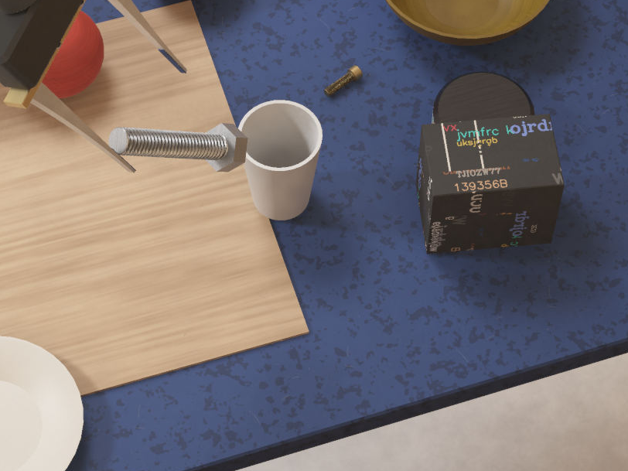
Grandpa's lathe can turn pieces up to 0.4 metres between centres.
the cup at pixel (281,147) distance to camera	1.5 metres
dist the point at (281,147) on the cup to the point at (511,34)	0.2 metres
